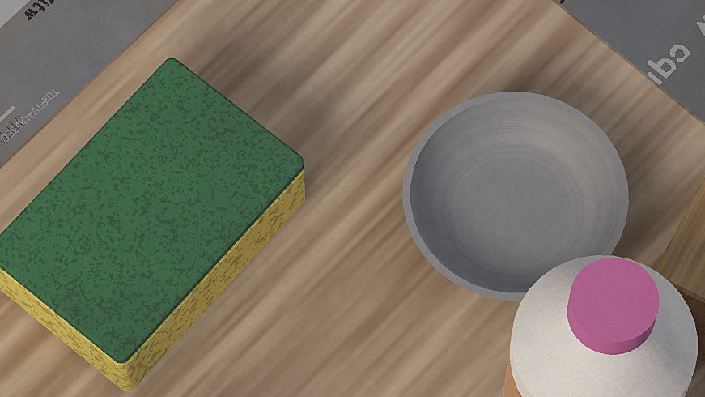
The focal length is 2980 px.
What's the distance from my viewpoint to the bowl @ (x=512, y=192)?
115.4cm
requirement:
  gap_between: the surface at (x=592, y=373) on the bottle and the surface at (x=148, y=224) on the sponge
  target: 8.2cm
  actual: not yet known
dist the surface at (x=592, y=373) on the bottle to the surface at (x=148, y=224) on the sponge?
19.5cm
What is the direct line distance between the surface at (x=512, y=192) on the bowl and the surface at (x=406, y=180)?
4.5cm
